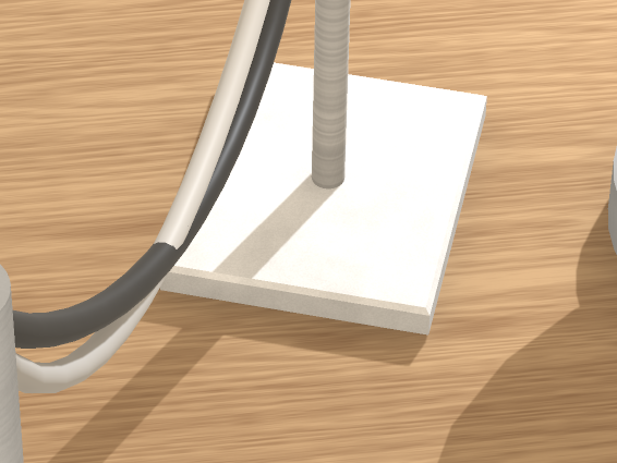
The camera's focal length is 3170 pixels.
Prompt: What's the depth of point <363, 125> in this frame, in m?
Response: about 1.3 metres

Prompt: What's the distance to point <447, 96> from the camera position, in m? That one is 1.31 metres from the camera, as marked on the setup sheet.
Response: 1.31 metres

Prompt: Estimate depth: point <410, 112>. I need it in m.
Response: about 1.3 metres

